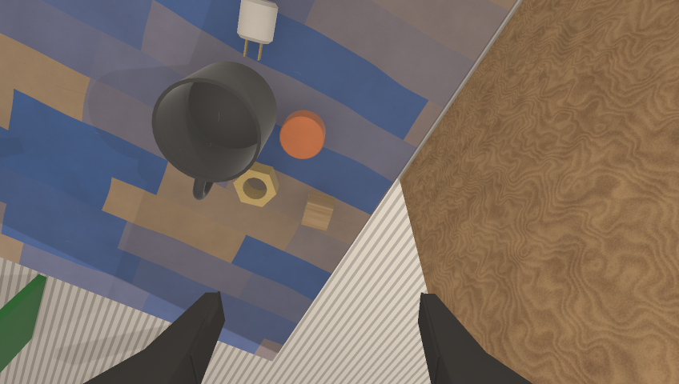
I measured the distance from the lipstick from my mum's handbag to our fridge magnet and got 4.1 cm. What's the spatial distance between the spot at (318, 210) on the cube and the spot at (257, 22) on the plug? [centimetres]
Looks like 18.2 cm.

